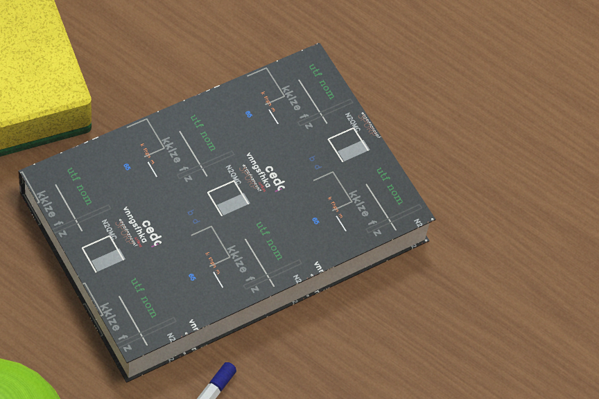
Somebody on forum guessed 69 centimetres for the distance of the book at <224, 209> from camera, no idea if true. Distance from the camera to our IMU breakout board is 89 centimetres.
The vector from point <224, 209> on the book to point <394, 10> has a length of 17 centimetres.
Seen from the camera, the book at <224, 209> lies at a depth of 105 centimetres.
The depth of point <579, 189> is 110 centimetres.
